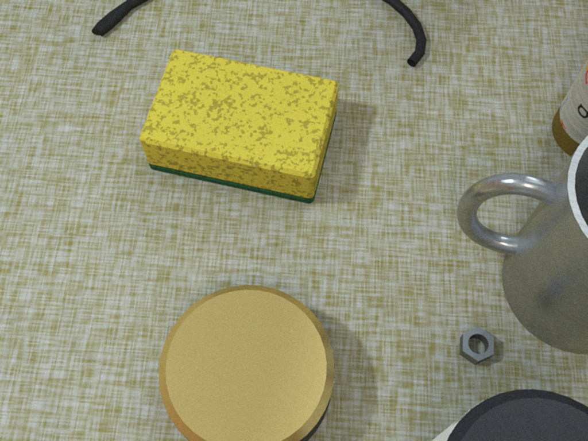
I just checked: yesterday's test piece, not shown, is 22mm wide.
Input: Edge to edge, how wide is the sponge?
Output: 71mm.
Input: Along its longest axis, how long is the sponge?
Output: 101mm.
